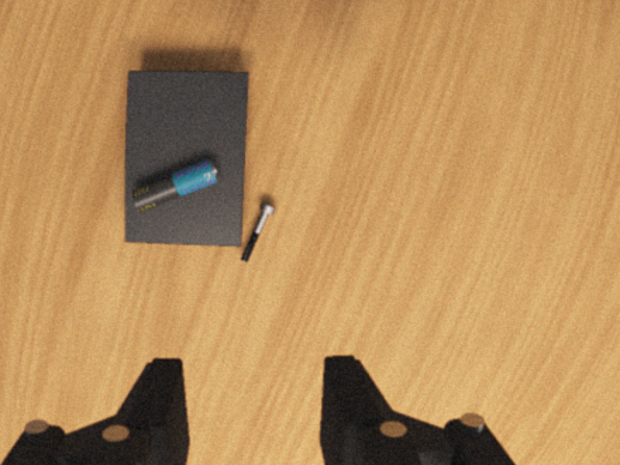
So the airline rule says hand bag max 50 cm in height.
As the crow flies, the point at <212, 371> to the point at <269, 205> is 13.2 cm.
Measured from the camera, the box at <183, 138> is 26.3 cm away.
